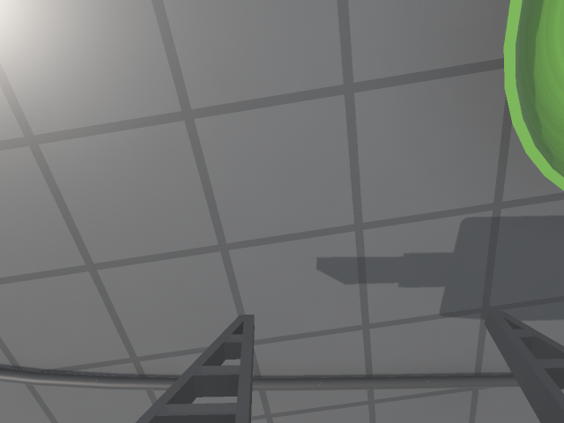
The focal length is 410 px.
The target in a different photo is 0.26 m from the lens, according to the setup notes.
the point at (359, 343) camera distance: 0.2 m.
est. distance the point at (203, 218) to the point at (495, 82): 0.116 m.
